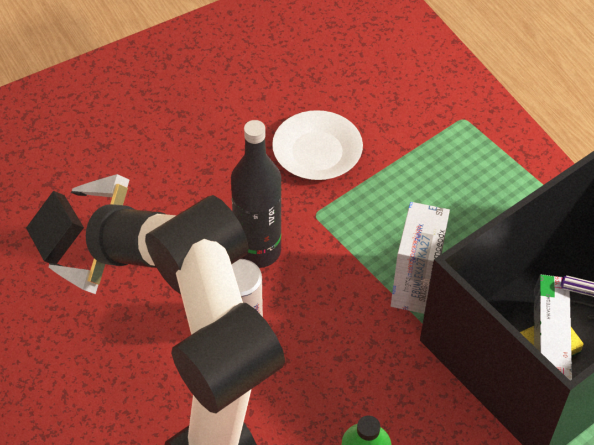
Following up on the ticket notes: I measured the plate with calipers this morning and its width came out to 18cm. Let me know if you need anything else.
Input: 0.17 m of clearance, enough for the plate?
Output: no
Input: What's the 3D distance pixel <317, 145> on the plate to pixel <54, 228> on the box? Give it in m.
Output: about 0.75 m
